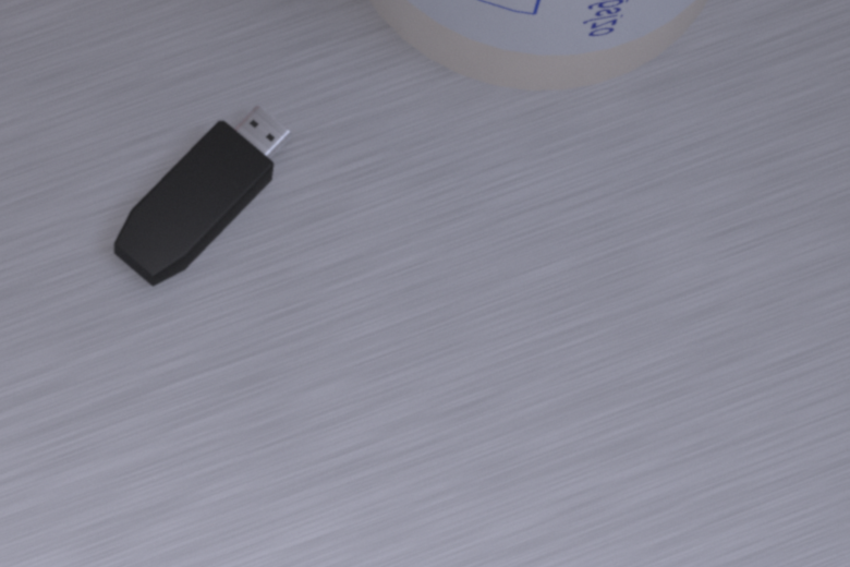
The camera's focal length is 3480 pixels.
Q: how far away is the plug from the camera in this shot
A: 58.2 cm
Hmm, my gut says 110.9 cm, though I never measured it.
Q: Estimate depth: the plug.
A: 58.2 cm
